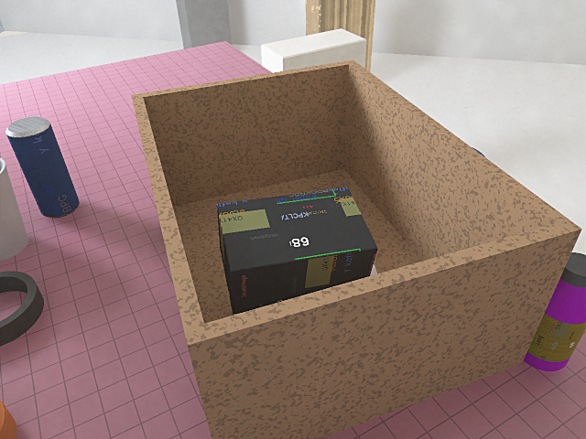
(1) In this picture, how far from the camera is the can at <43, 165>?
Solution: 62 cm
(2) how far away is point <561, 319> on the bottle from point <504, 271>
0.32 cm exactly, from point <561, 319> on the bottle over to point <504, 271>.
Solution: Roughly 10.8 cm. The 0.32 cm figure must have the wrong number or unit.
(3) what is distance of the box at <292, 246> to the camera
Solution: 40.4 cm
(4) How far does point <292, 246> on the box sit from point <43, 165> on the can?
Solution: 40.1 cm
